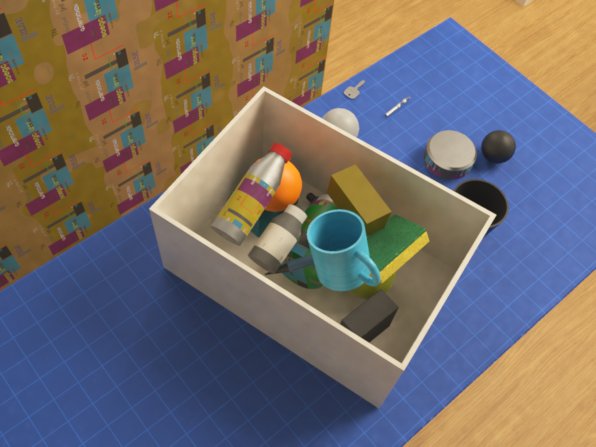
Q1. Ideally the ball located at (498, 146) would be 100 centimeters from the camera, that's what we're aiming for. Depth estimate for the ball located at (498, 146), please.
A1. 110.4 centimeters

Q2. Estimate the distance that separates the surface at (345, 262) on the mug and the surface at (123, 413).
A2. 36.8 centimeters

